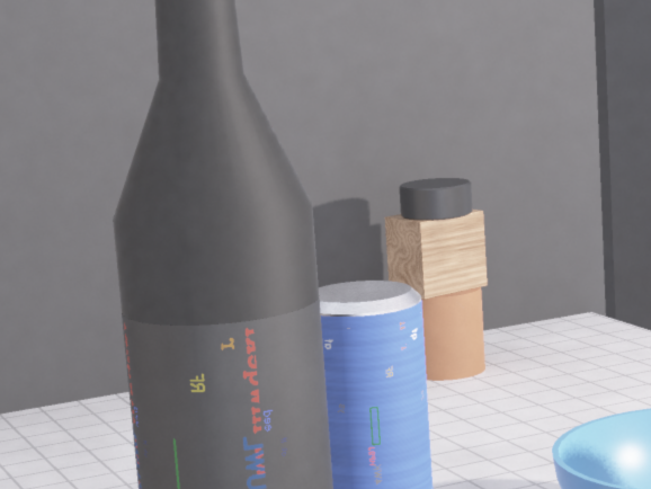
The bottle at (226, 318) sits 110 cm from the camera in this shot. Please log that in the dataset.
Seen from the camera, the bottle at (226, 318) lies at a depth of 110 cm.
